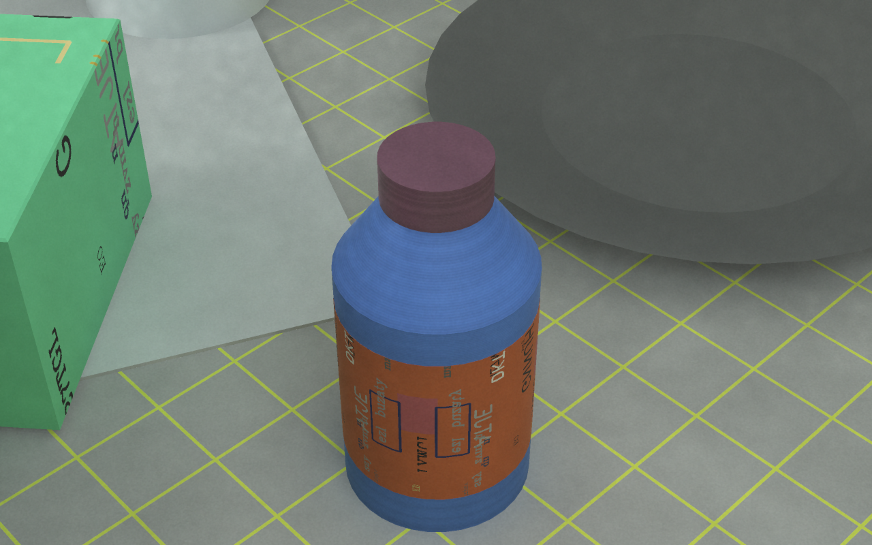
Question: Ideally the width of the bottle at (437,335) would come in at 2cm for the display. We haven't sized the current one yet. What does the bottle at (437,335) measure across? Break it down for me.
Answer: Distance ≈ 36.1 cm
Opposite edges: (335, 327), (537, 327)
Size in the image = 537 - 335 = 202 px
Focal length ≈ 1340 px
Actual size = distance * size in the image / focal length = 36.1 * 202 / 1340 = 5.4 cm
